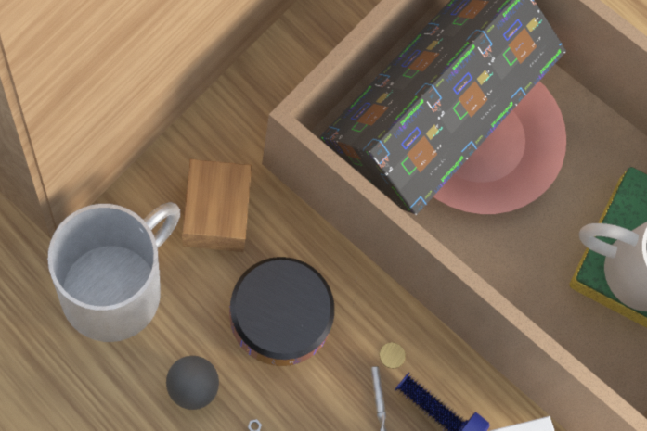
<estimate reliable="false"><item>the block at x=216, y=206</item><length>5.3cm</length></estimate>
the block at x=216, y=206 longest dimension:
7.2cm
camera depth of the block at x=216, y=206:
118.4cm
